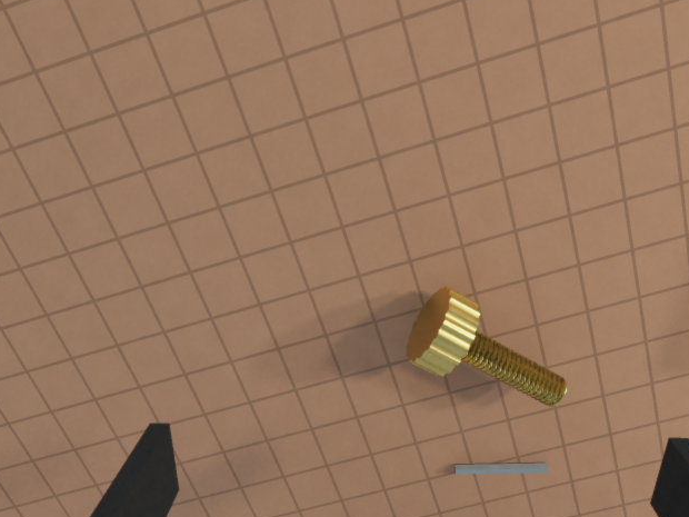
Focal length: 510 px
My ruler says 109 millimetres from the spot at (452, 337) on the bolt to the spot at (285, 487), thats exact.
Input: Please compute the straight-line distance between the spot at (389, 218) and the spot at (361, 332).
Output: Approx. 45 millimetres
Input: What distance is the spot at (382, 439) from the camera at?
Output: Approx. 208 millimetres
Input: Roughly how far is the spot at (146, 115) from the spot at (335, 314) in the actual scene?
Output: Approx. 92 millimetres
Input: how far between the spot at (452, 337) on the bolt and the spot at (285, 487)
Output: 109 millimetres
